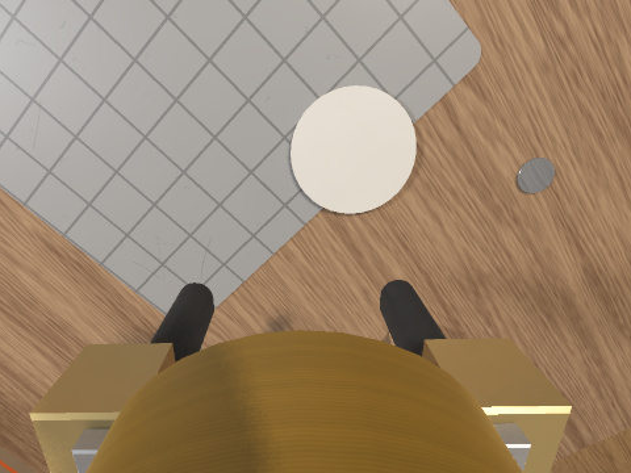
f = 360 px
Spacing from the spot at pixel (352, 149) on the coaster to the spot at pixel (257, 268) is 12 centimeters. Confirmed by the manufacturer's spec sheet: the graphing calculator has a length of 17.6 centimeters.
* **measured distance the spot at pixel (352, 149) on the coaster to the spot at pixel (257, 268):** 12 centimeters.
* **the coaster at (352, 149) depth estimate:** 25.8 centimeters.
